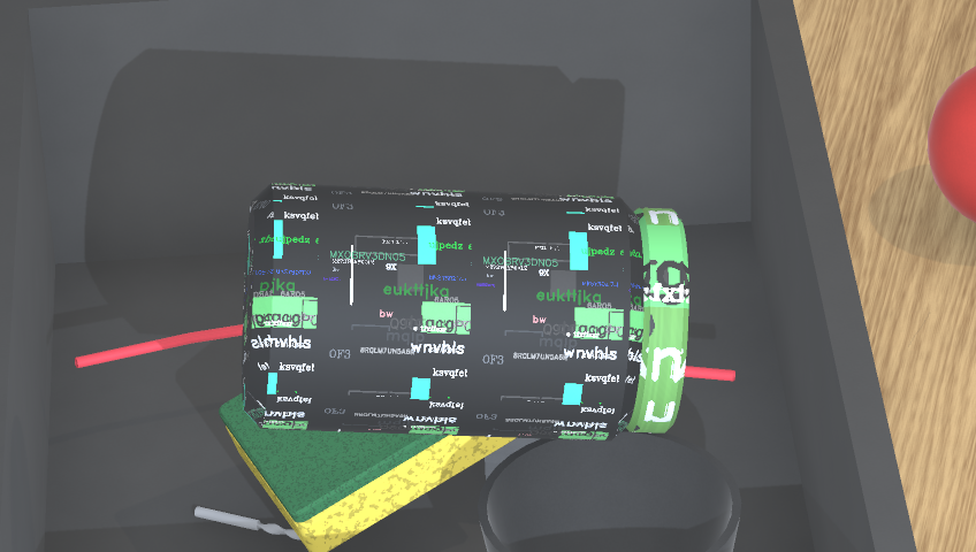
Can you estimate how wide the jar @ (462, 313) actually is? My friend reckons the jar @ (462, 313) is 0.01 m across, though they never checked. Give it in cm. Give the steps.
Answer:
Depth ≈ 146.1 cm
Opposite edges: (461, 434), (470, 191)
Span in pixels = sqrt((470 - 461)^2 + (434 - 191)^2) = 243 px
Focal length ≈ 4400 px
True span = depth * span in pixels / focal length = 146.1 * 243 / 4400 = 8.1 cm
